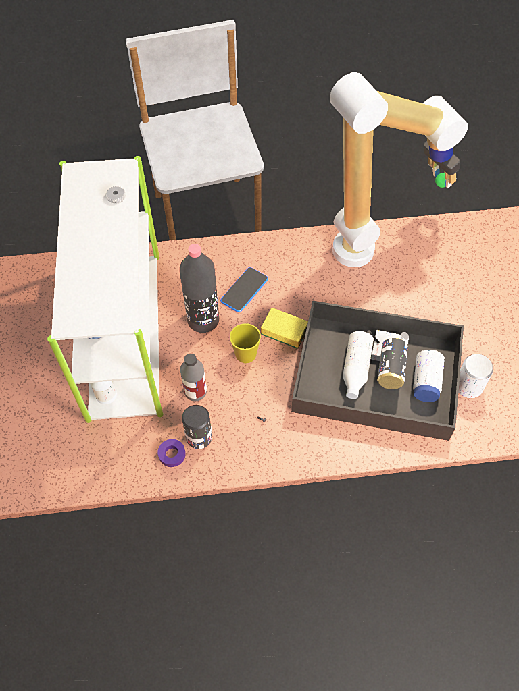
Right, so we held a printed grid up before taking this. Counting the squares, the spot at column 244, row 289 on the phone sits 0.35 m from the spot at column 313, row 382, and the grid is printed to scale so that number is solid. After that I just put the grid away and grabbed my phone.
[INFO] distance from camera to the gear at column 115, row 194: 1.83 m.
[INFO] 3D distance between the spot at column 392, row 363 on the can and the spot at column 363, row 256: 0.4 m.
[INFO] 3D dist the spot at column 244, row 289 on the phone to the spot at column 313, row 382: 0.35 m.
